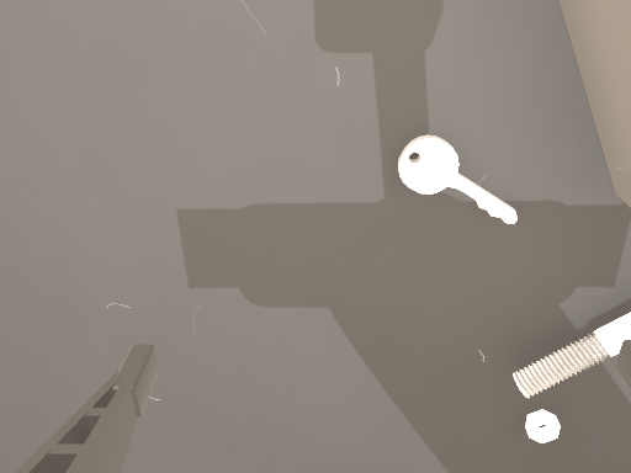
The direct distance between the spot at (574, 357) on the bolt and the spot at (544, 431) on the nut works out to 5.3 centimeters.
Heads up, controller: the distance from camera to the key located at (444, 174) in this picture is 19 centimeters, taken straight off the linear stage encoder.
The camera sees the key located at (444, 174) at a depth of 19 centimeters.
